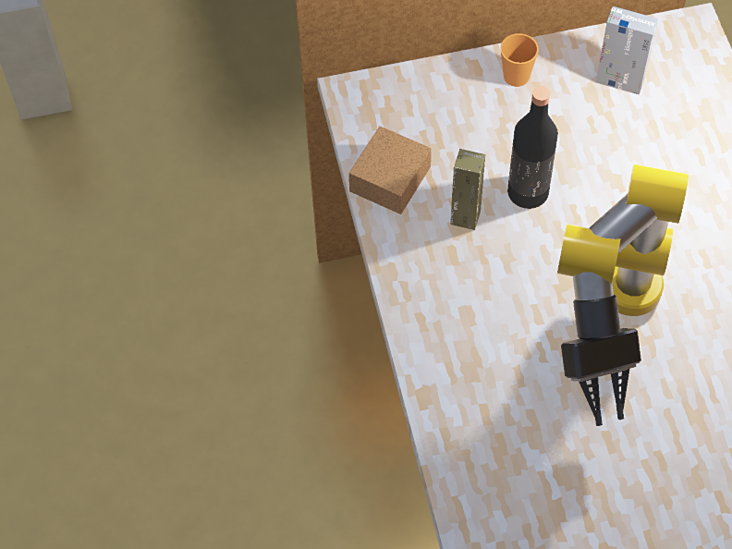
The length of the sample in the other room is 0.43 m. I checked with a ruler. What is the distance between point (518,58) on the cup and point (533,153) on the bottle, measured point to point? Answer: Roughly 0.36 m in a straight line.
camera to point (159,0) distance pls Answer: The camera is 4.26 m from point (159,0).
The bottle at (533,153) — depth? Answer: Somewhere near 2.69 m.
